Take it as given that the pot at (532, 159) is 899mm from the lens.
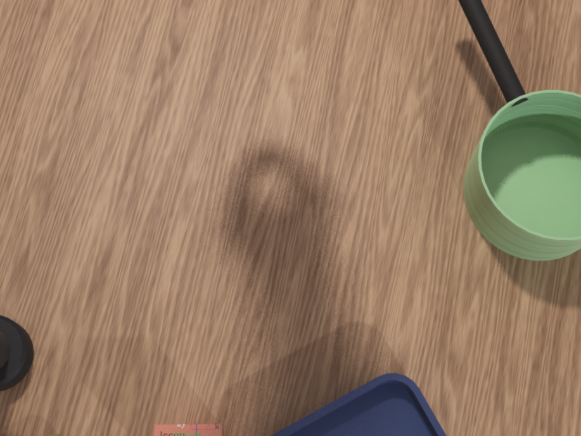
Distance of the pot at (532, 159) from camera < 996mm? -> Yep.
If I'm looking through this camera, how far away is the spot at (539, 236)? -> Around 797mm.
